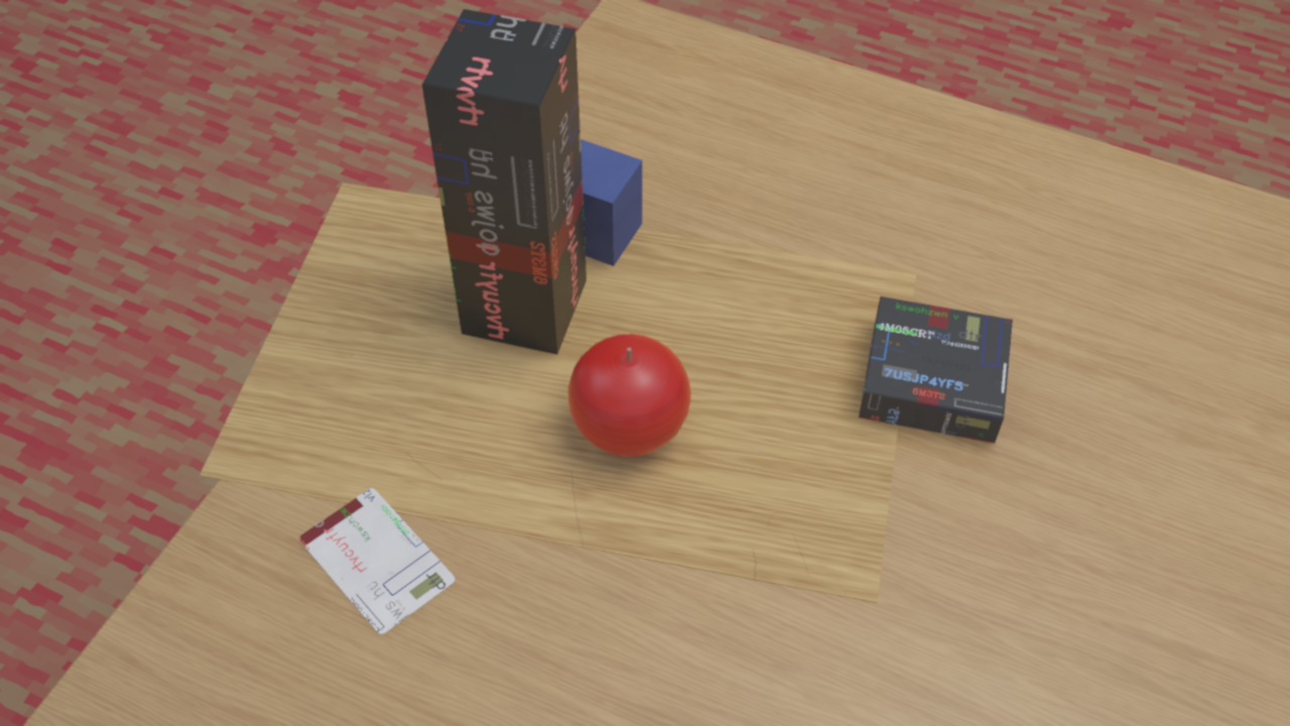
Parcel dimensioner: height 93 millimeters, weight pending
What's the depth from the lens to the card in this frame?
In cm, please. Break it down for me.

True span ≈ 5.3 cm
Opposite edges: (341, 589), (411, 530)
Span in pixels = √((411 − 341)² + (589 − 530)²) = 92 px
Focal length ≈ 1370 px
Depth = focal length × true span / span in pixels = 1370 × 5.3 / 92 = 78.9 cm
